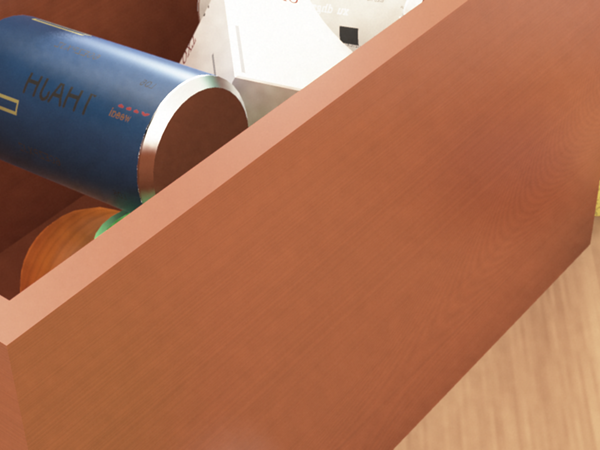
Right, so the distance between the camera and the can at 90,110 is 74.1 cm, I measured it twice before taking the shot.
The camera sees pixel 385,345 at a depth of 77.4 cm.
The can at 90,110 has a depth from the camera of 74.1 cm.
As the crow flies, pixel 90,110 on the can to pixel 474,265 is 24.7 cm.
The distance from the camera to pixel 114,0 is 97.4 cm.
